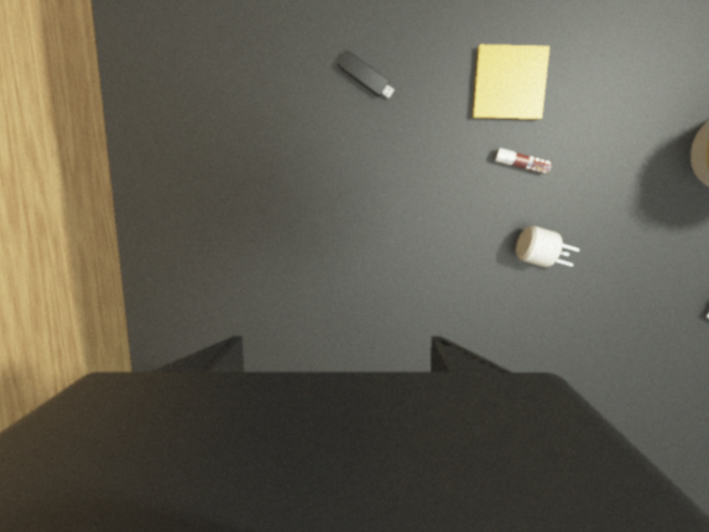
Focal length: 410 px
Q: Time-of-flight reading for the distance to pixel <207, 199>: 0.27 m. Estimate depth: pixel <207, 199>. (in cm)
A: 27cm.
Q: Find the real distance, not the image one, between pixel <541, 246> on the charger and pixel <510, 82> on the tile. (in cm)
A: About 10.2cm.
